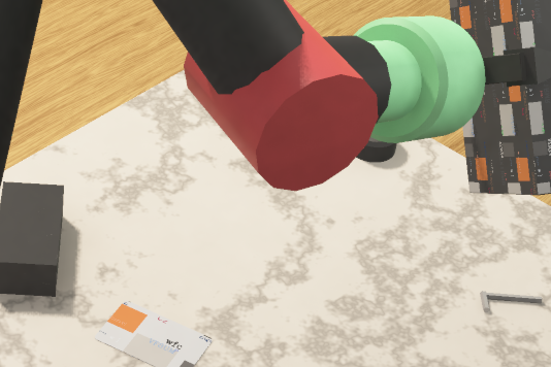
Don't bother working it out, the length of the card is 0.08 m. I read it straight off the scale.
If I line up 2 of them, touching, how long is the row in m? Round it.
0.16 m.
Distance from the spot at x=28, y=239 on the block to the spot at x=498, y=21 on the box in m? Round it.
0.46 m.
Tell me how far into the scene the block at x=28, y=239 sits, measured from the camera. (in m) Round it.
1.24 m.
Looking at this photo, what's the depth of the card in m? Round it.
1.2 m.
